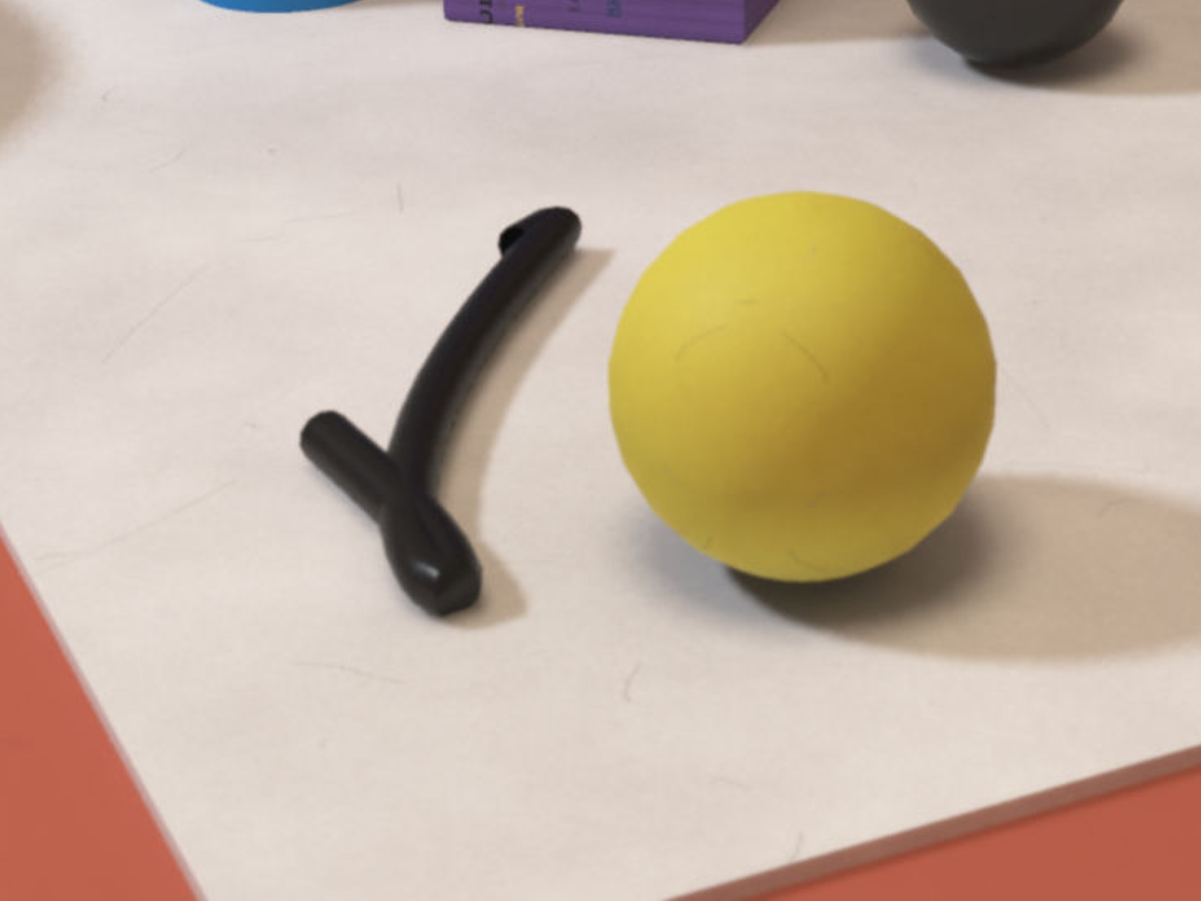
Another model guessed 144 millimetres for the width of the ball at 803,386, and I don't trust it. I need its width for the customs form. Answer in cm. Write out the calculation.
Depth ~ 30.9 cm
Opposite edges: (608, 386), (995, 386)
Size in pixels = 995 - 608 = 387 px
Focal length ~ 2870 px
Physical size = depth * size in pixels / focal length = 30.9 * 387 / 2870 = 4.2 cm
